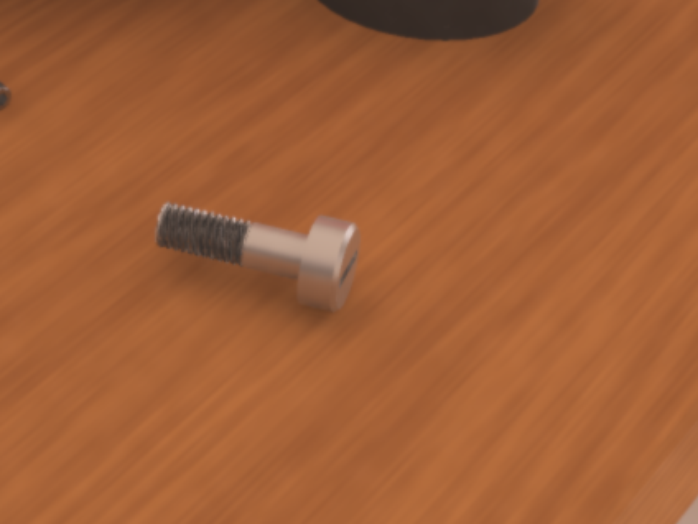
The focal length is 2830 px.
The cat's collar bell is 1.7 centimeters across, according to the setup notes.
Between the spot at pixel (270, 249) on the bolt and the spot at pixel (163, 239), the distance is 2.4 centimeters.
